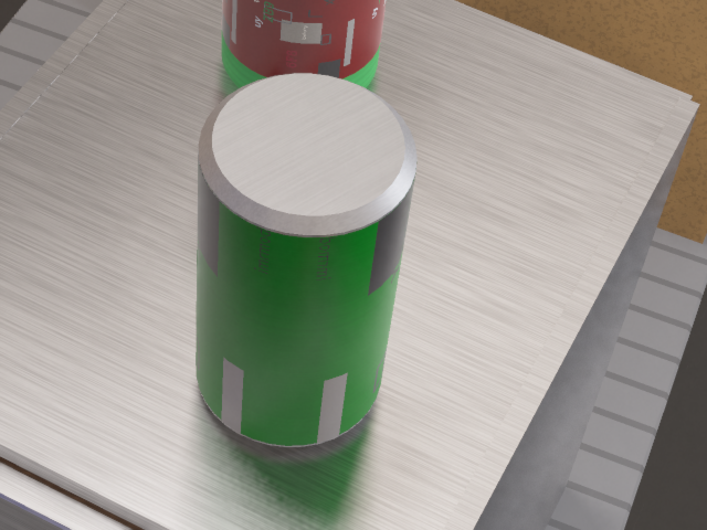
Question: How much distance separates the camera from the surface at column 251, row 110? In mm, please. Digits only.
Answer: 497

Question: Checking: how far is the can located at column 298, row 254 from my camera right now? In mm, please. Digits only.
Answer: 481

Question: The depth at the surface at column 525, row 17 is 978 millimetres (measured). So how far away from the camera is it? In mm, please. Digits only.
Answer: 978

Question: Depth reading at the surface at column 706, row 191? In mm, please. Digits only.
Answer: 1021

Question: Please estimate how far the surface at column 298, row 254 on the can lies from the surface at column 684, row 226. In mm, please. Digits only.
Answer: 614

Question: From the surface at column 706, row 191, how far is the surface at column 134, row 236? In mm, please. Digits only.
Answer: 503

